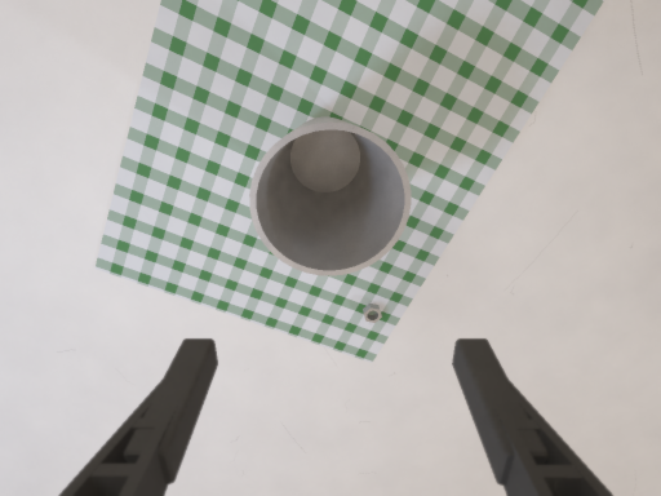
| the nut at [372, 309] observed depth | 12.3 in |
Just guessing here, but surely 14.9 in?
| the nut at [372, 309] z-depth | 12.3 in |
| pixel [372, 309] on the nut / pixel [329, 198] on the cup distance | 3.8 in |
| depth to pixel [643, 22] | 9.5 in |
